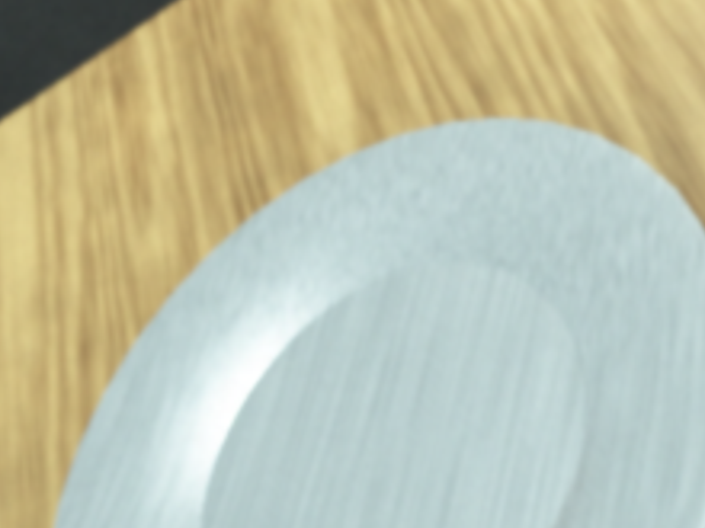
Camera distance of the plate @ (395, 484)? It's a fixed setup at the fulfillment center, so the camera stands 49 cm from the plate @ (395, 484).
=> The plate @ (395, 484) sits 49 cm from the camera.
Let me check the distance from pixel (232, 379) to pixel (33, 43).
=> Straight-line distance, pixel (232, 379) to pixel (33, 43): 270.1 cm.
